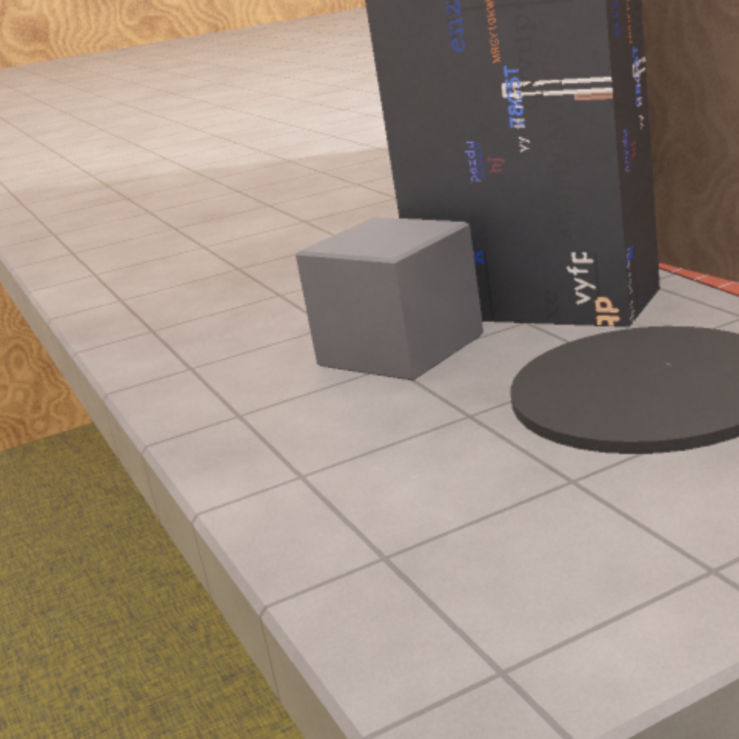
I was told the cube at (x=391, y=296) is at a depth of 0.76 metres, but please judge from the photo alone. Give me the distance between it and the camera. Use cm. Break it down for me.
True size ≈ 6.1 cm
Edges: (307, 310), (477, 287)
Apparent size = √((477 - 307)² + (310 - 287)²) = 172 px
Focal length ≈ 1100 px
Depth = focal length × true size / apparent size = 1100 × 6.1 / 172 = 39.0 cm
